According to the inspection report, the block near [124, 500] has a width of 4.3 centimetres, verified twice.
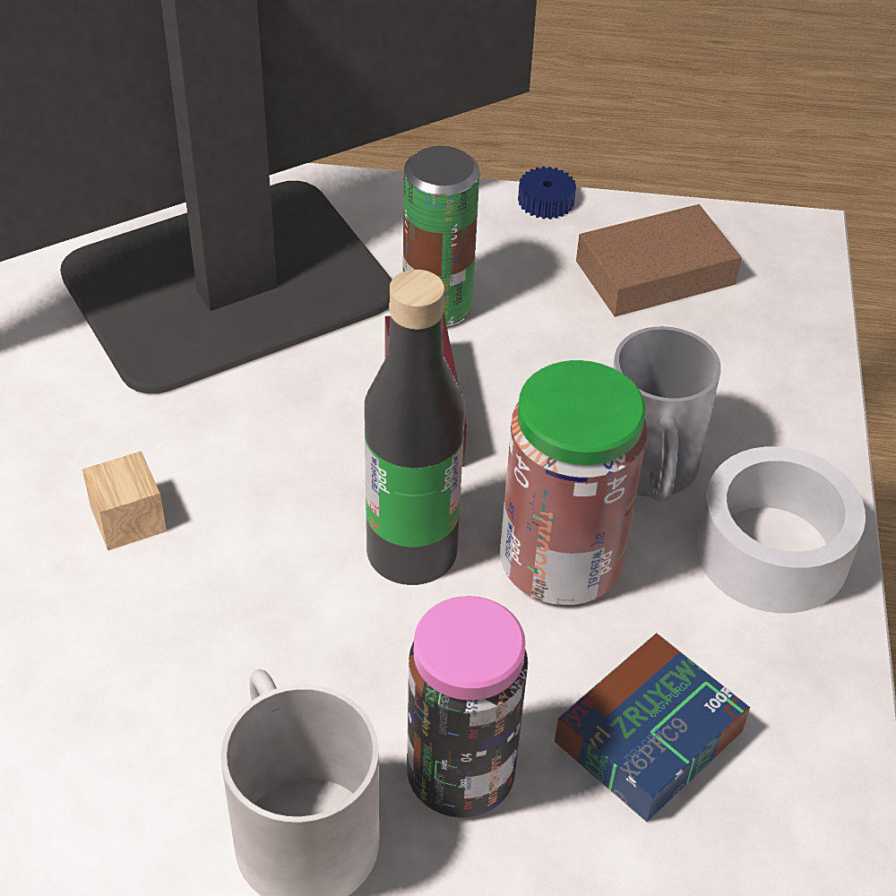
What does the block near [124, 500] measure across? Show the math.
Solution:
Actual size = 4.3 cm (given)
So the width is 4.3 cm.
